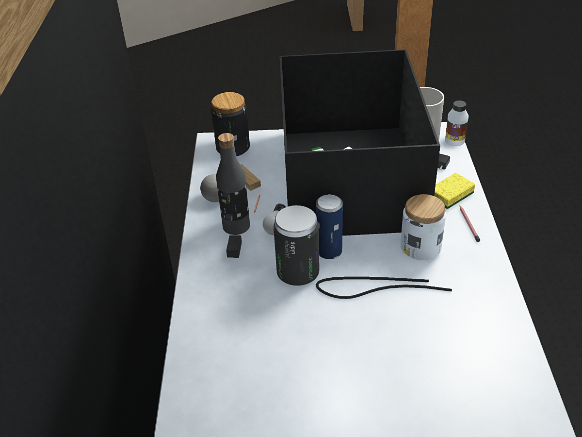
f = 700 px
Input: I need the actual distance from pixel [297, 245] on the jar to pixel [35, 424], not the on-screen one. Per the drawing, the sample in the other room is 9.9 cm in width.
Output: around 54.2 cm
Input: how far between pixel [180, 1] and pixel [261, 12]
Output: around 54.7 cm
